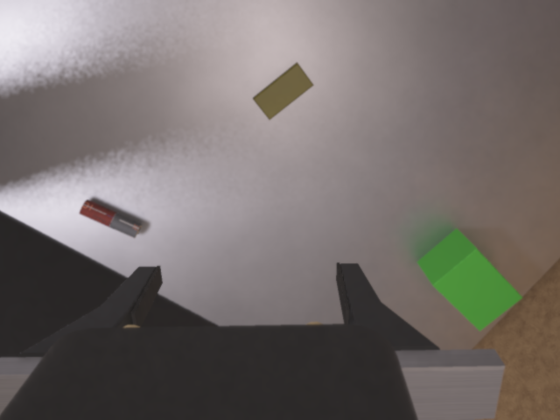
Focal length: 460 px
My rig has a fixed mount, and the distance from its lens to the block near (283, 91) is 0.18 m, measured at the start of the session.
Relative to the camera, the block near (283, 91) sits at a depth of 0.18 m.
